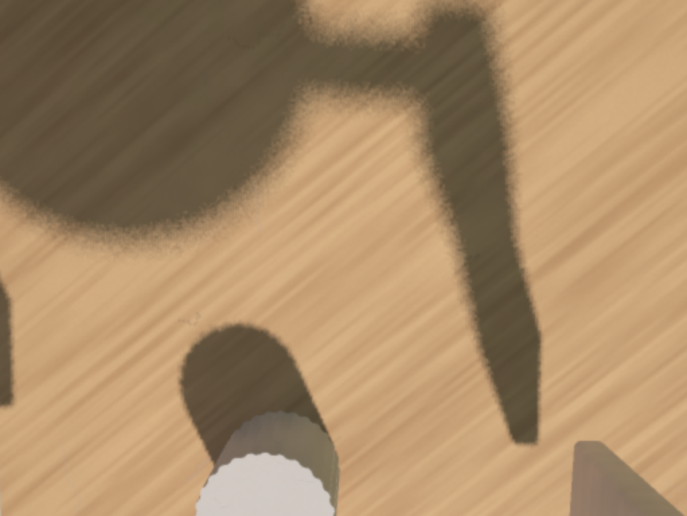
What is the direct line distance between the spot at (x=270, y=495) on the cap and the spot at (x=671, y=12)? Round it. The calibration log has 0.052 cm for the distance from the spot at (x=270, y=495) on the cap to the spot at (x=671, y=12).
It looks closer to 12 cm, so I'd double-check that 0.052 cm.
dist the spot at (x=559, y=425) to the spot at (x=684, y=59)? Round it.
Roughly 8 cm.
